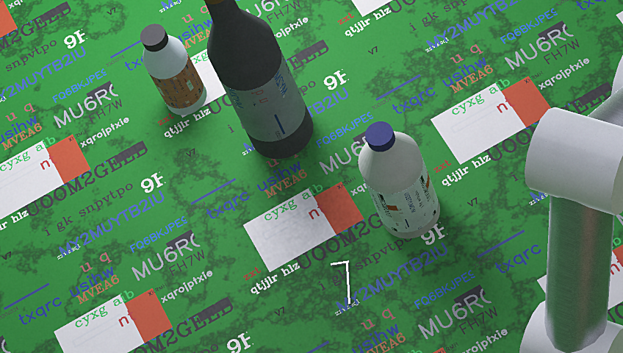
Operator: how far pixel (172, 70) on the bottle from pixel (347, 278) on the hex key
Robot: About 0.32 metres
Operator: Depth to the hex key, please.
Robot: About 2.19 metres
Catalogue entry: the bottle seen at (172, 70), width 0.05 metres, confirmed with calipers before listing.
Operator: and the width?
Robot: 0.05 metres
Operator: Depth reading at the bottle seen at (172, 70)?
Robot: About 2.31 metres
